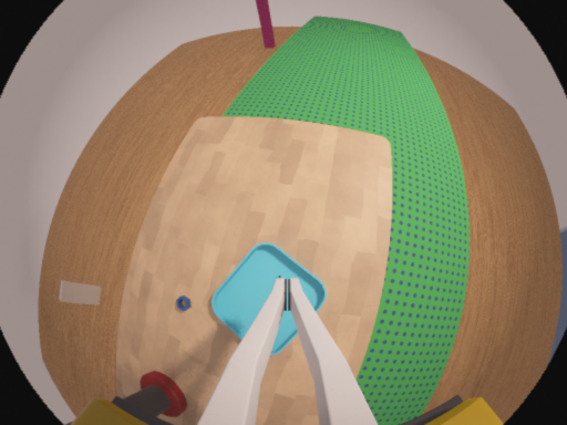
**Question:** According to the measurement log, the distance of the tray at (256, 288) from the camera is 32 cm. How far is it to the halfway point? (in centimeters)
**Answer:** 16 cm.

